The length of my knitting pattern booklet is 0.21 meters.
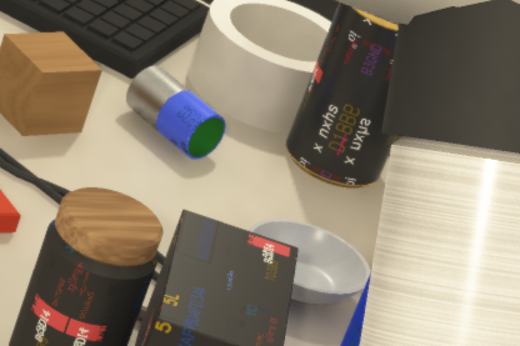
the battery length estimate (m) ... 0.07
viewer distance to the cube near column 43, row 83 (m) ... 1.64
